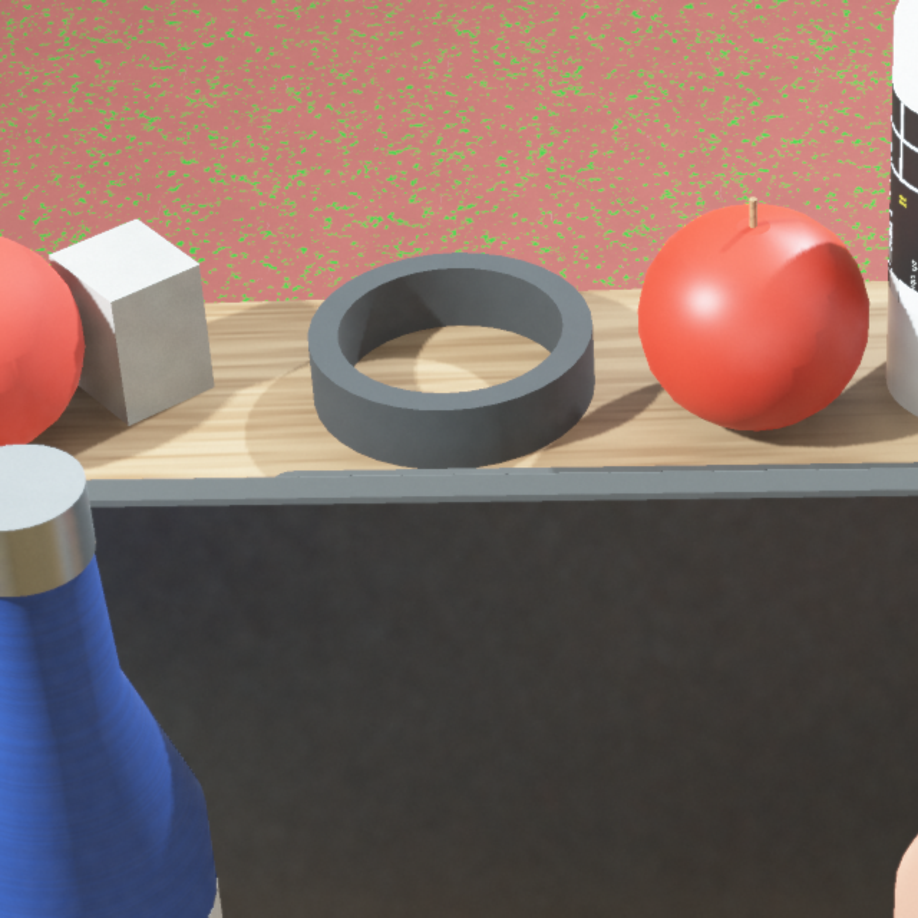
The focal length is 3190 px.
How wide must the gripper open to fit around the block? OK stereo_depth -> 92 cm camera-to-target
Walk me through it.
Depth ≈ 92.0 cm (your figure)
Opposite edges: (84, 333), (204, 306)
Size in the image = √((204 - 84)² + (333 - 306)²) = 123 px
Real size = depth × size in the image / focal length = 92.0 × 123 / 3190 = 3.5 cm
